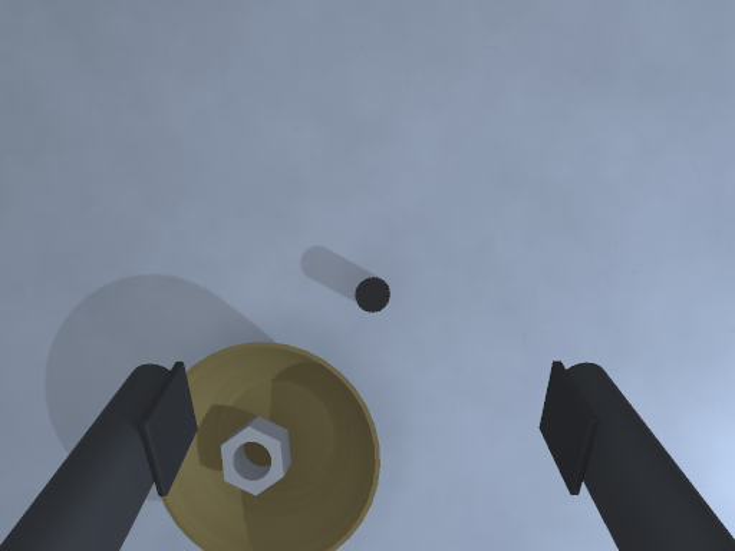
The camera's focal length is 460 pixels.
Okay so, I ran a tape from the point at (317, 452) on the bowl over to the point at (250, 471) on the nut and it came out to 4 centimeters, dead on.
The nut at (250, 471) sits 26 centimeters from the camera.
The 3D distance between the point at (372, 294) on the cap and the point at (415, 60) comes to 14 centimeters.
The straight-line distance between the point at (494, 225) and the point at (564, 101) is 8 centimeters.
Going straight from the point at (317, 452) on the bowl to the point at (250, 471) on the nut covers 4 centimeters.
